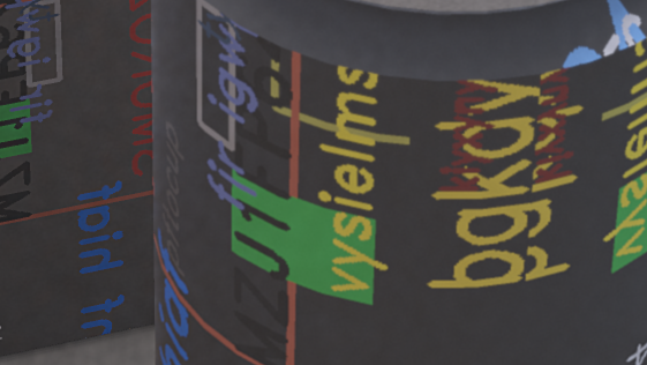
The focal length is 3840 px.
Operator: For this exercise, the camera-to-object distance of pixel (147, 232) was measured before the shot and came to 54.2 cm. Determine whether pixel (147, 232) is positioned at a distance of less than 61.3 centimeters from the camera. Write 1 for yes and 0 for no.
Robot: 1
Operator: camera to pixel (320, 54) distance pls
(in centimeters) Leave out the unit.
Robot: 39.3
